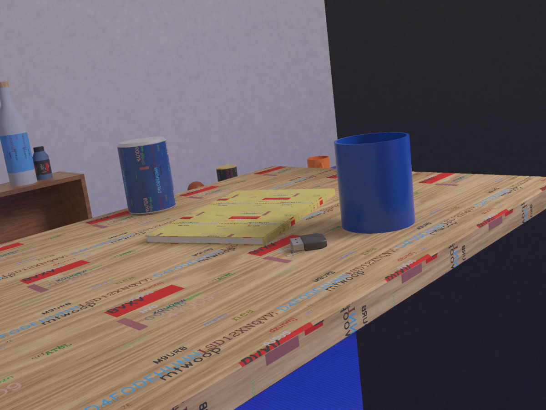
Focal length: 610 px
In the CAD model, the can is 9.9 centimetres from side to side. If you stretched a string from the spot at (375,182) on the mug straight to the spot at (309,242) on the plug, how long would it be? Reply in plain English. It comes to 13.9 centimetres.
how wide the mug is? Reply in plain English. 11.5 centimetres
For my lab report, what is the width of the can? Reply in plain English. 9.9 centimetres wide.
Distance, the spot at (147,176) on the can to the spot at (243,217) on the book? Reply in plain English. I get 26.8 centimetres.
